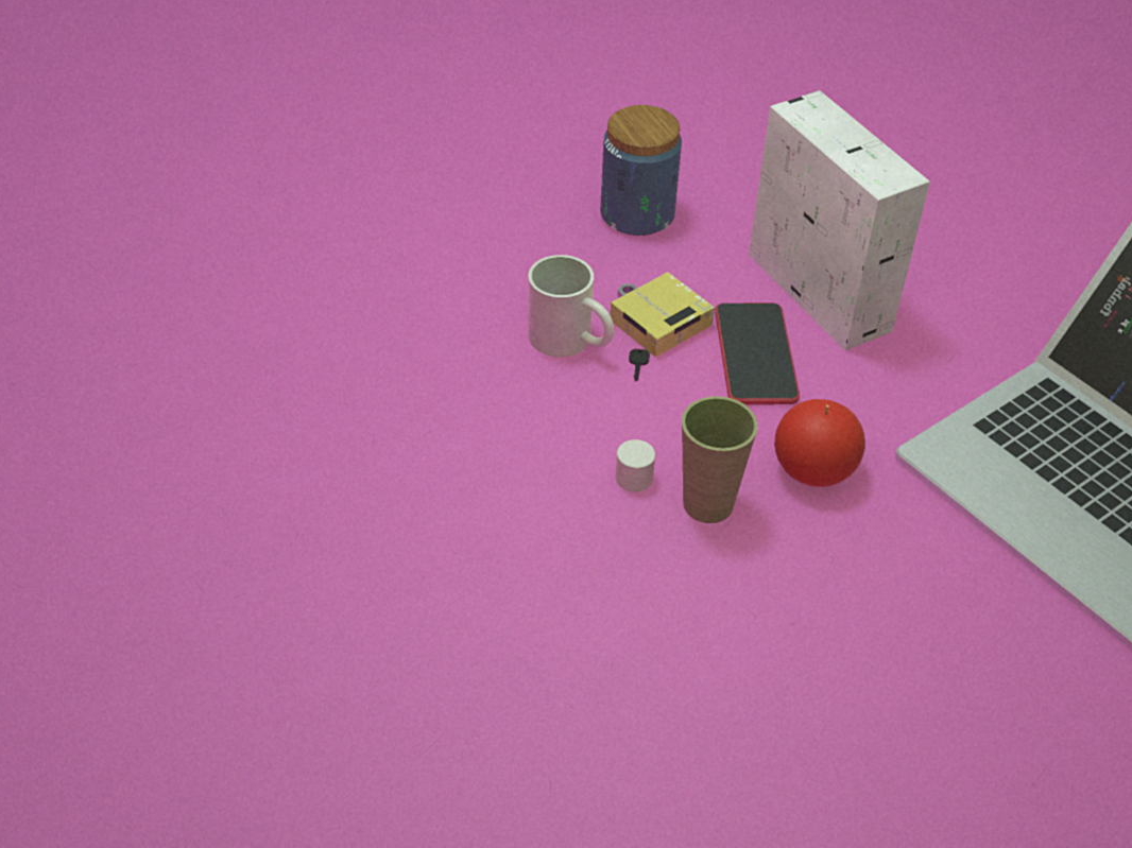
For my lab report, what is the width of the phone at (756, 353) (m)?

0.07 meters.

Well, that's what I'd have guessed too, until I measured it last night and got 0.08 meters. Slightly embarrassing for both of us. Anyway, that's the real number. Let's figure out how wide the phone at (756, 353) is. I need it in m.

0.08 meters.

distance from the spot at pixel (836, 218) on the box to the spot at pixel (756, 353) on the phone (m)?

0.18 meters.

